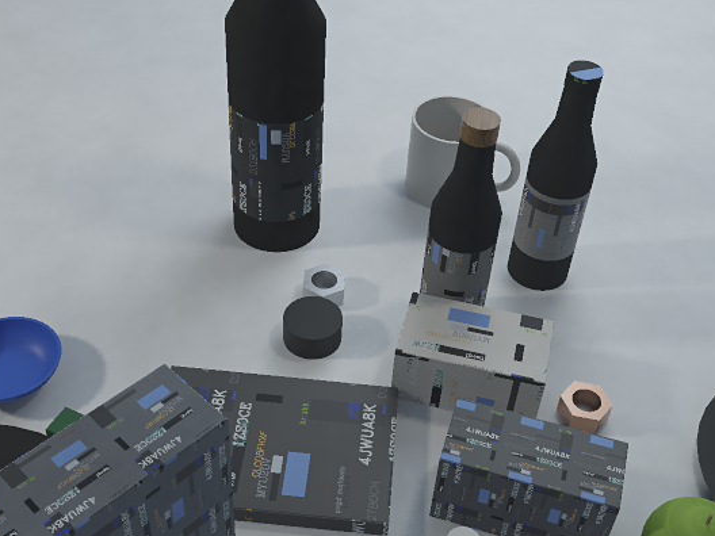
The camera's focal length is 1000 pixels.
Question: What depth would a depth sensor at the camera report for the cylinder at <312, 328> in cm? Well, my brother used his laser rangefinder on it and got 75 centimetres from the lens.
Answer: 75

